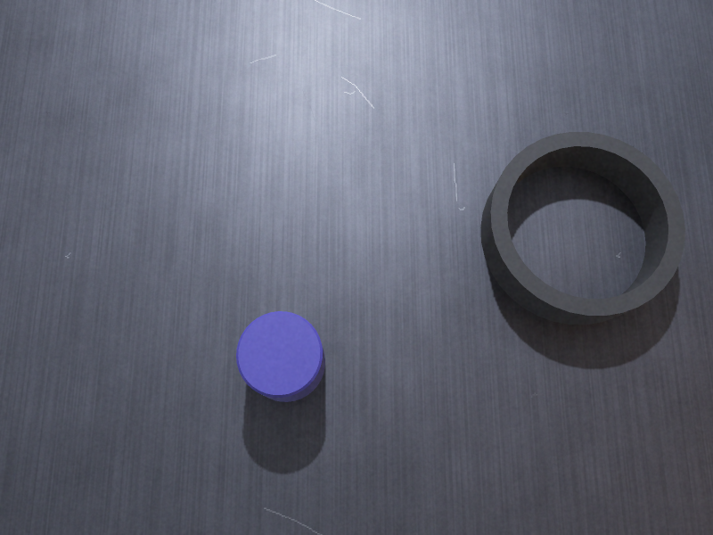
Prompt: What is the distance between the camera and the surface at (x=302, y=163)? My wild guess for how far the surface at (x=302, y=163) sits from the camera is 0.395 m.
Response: 0.332 m

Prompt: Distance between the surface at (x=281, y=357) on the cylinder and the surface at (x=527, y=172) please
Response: 0.155 m

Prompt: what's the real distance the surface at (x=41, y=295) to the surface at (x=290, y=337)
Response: 0.133 m

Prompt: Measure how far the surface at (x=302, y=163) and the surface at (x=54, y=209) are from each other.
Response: 0.128 m

